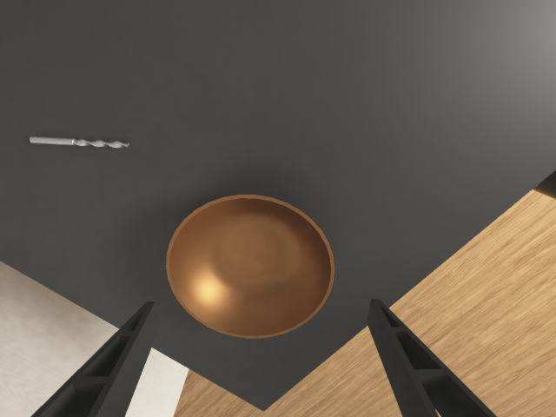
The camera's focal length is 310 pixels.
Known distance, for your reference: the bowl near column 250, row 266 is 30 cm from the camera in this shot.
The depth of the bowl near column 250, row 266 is 30 cm.
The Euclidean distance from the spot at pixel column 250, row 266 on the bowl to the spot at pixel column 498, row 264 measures 133 cm.
